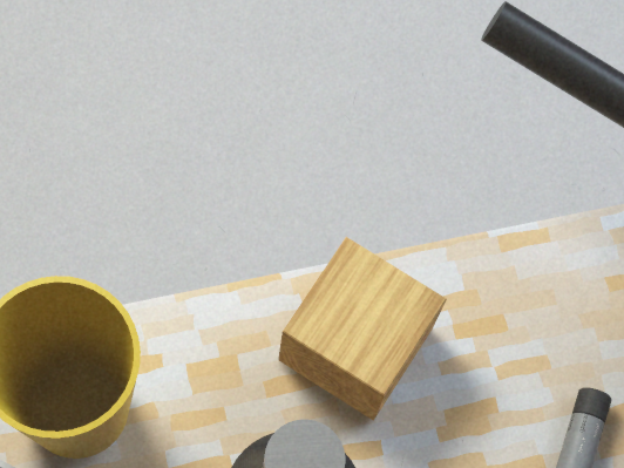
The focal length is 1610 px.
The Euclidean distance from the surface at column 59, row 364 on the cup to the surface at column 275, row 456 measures 10.4in.
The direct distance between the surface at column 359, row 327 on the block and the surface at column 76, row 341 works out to 5.6in.
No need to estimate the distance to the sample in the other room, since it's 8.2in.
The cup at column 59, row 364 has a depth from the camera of 32.6in.
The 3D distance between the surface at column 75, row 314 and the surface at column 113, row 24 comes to 32.9in.
